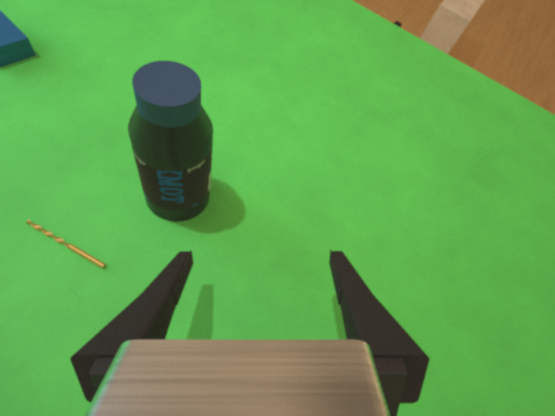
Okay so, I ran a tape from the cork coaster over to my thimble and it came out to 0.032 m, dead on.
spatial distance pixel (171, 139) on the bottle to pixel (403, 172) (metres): 0.2
